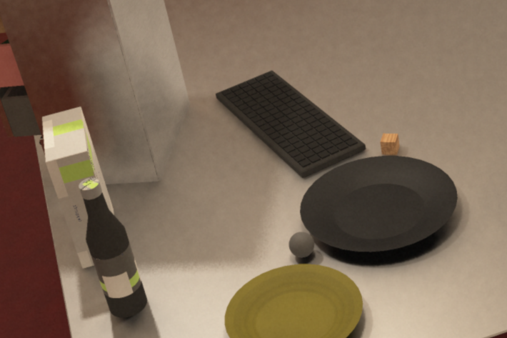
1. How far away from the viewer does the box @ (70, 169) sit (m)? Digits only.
1.63
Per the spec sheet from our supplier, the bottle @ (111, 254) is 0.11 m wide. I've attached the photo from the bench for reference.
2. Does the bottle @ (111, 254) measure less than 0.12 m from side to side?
yes
